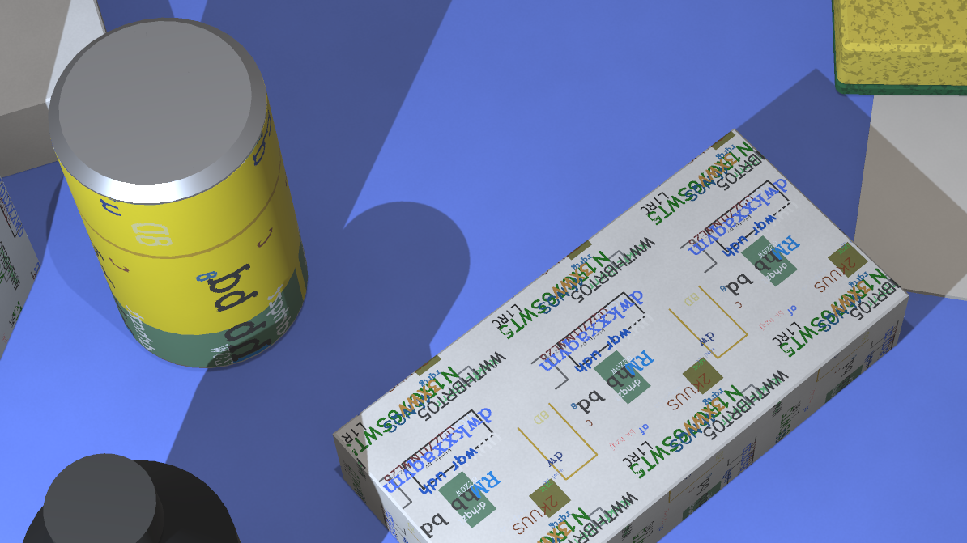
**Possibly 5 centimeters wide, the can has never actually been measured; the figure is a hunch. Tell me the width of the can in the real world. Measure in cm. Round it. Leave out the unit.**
6

